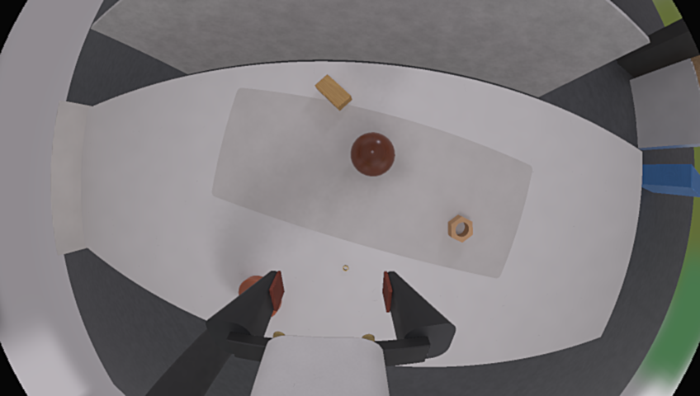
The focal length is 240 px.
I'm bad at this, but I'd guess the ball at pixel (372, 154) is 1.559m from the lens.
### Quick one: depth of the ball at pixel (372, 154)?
Roughly 0.312m.

